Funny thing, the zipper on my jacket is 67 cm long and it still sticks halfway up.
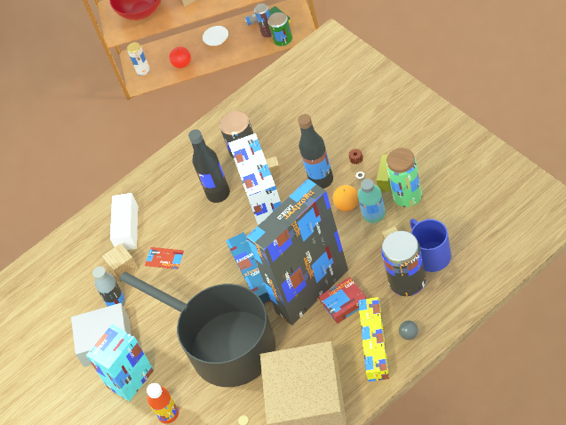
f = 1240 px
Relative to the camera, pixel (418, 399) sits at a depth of 368 cm.
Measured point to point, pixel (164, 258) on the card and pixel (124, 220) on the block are 13 cm apart.
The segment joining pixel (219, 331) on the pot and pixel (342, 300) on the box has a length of 29 cm.
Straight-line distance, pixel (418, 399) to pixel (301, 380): 115 cm.
